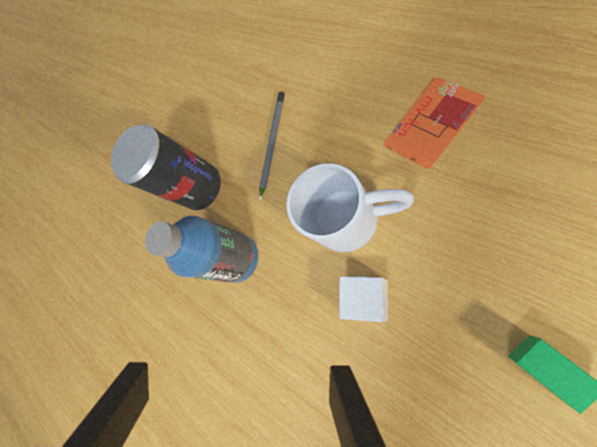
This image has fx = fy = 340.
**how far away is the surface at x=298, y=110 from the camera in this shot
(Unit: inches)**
16.5

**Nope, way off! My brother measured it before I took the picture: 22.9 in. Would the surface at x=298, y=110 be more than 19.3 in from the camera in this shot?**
yes

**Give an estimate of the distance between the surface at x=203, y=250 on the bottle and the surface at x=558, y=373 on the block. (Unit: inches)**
15.3

